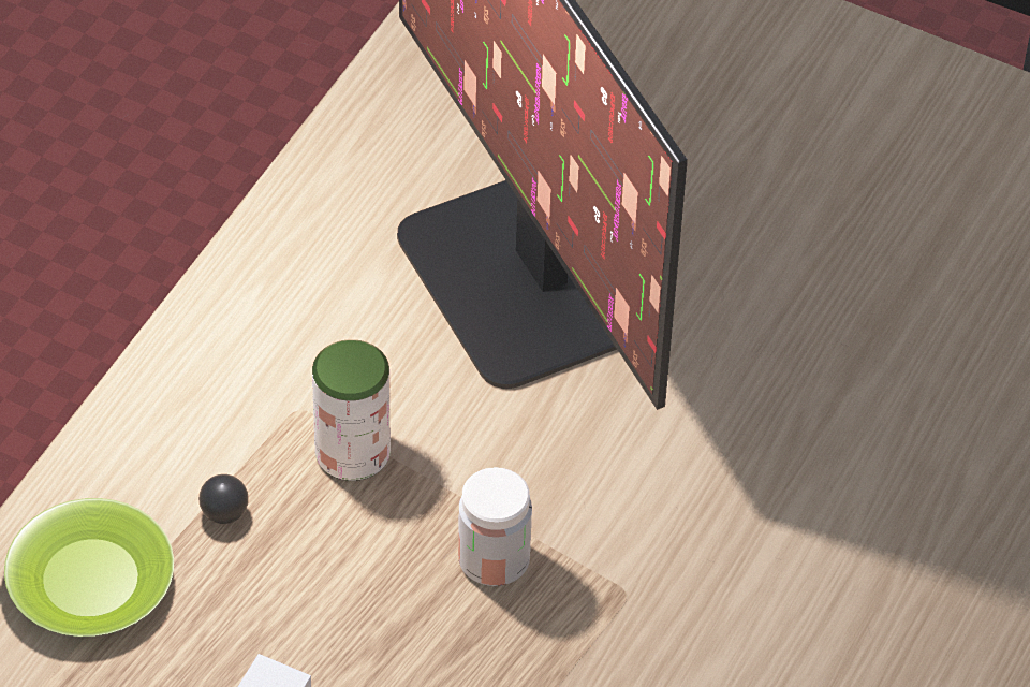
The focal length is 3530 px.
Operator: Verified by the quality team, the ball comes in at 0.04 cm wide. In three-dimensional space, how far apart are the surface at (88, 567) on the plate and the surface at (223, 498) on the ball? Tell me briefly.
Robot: ~0.13 m
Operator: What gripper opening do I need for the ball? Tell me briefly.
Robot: It looks closer to 0.04 m, so I'd double-check that 0.04 cm.
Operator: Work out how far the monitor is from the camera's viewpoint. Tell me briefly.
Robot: Around 3.03 m.
